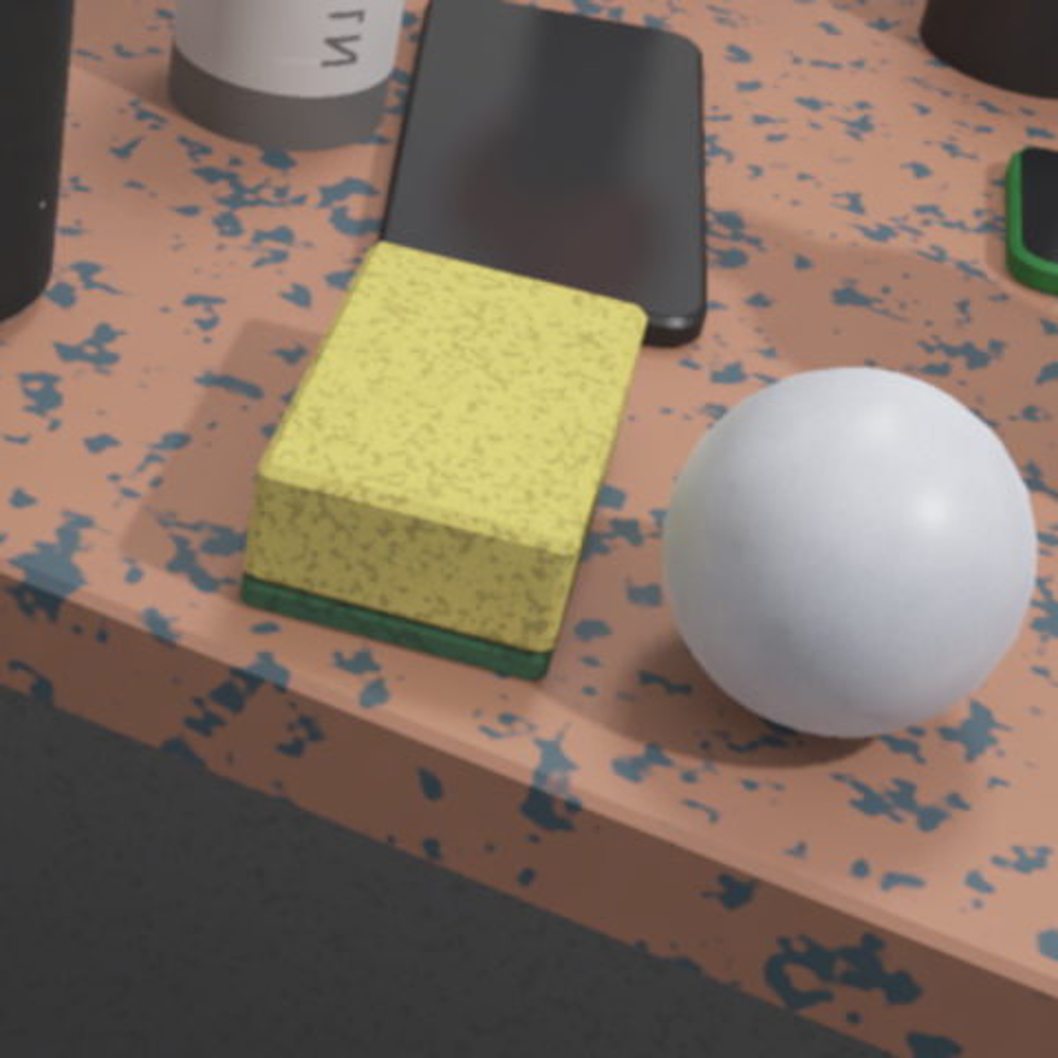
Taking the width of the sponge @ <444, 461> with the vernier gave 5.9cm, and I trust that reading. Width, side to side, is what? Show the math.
Real span = 5.9 cm (as stated)
So the width is 5.9 cm.
